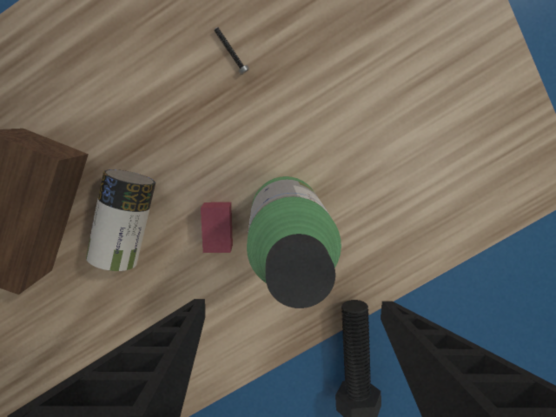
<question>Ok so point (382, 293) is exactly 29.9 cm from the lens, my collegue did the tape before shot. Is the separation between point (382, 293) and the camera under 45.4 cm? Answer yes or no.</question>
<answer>Yes</answer>
